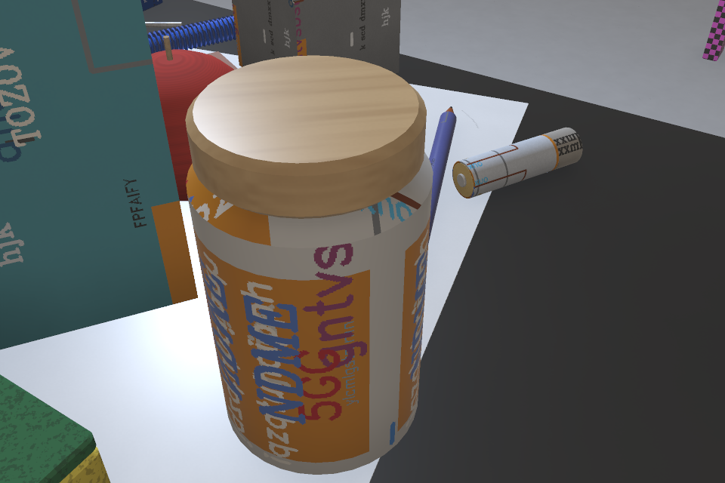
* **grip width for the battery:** 17 millimeters
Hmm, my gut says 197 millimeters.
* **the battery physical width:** 17 millimeters
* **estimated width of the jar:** 60 millimeters
